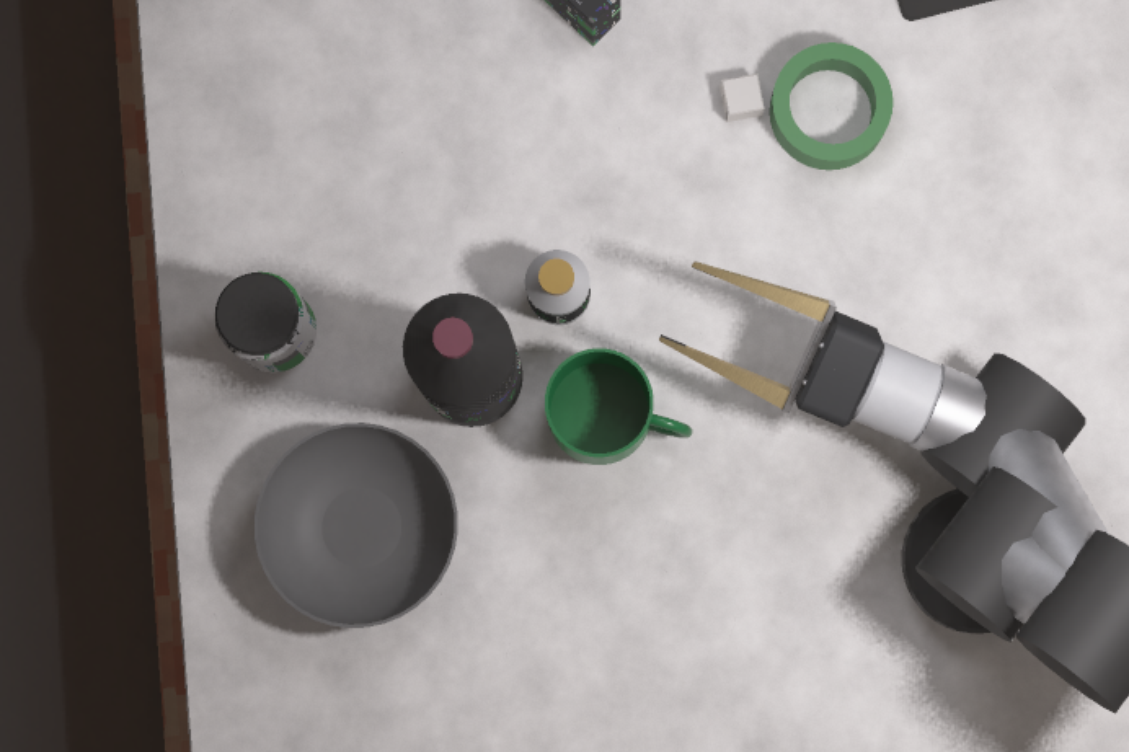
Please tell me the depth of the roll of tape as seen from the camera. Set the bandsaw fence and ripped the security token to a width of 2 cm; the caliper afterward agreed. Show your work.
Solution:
Real size ≈ 10.4 cm
Endpoints: (777, 79), (883, 132)
Apparent size = √((883 - 777)² + (132 - 79)²) = 119 px
Focal length ≈ 2680 px
Depth = focal length · real size / apparent size = 2680 · 10.4 / 119 = 234.2 cm
